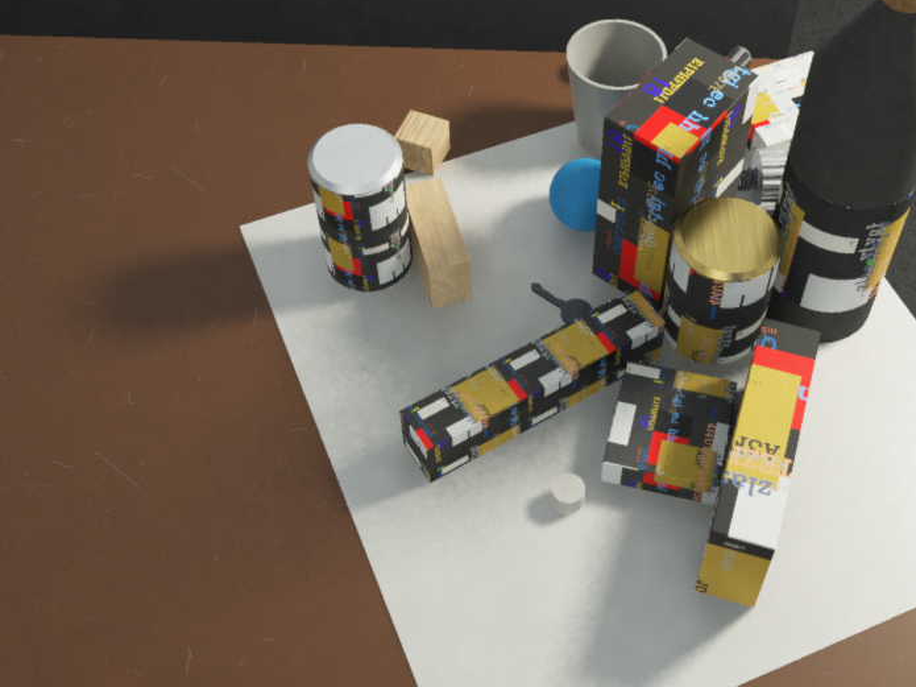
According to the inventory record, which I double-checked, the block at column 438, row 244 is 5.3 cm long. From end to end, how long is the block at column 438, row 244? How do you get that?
Actual size = 5.3 cm, as given
No estimate is needed, so the answer is 5.3 cm.
